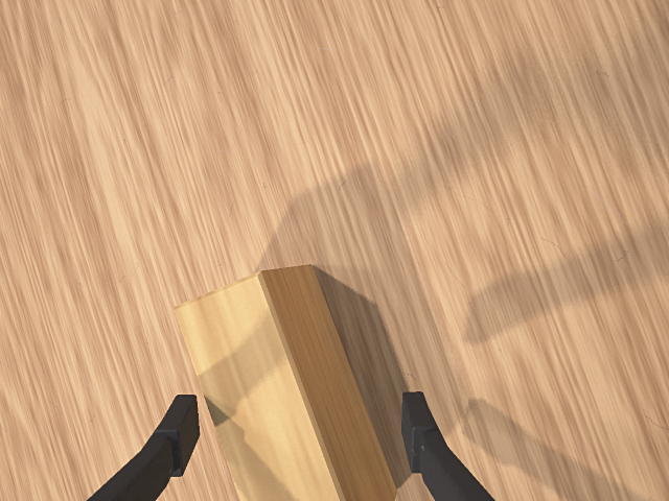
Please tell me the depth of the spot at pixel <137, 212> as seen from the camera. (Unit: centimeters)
22.1
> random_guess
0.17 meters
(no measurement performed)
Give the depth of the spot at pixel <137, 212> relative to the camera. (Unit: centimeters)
22.1
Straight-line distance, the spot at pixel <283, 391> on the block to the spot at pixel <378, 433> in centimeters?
6.4
